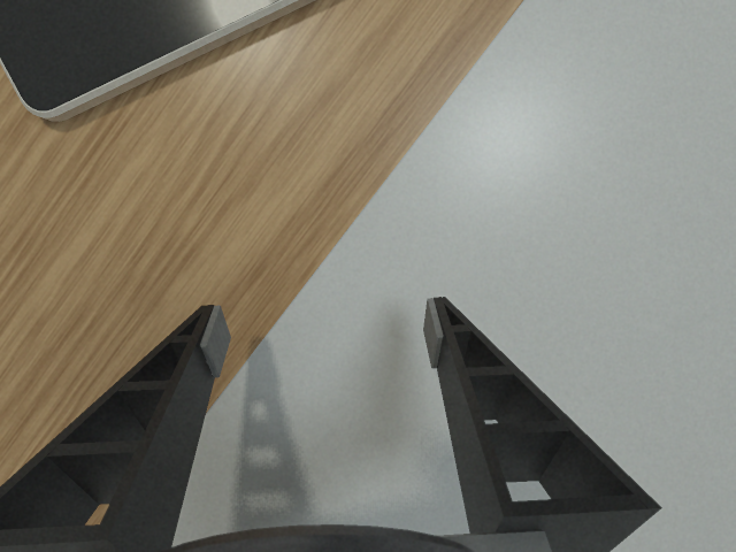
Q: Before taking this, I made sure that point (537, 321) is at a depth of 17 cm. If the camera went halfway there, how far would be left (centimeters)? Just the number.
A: 8.5
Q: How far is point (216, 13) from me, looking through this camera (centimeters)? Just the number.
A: 14.4
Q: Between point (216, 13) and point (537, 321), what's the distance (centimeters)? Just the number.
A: 17.7
